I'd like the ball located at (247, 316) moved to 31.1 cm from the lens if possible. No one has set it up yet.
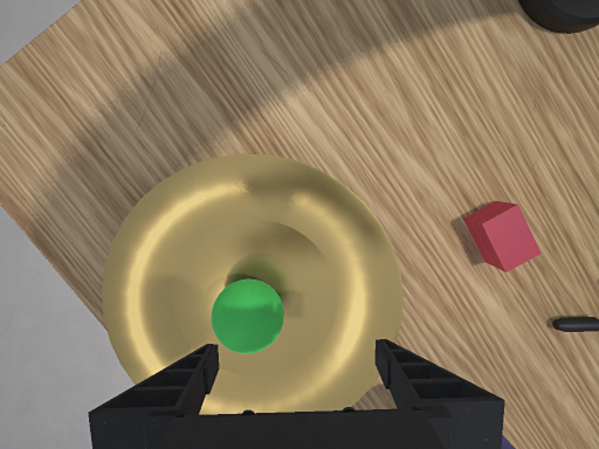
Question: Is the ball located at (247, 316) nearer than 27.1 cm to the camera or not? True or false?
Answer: True

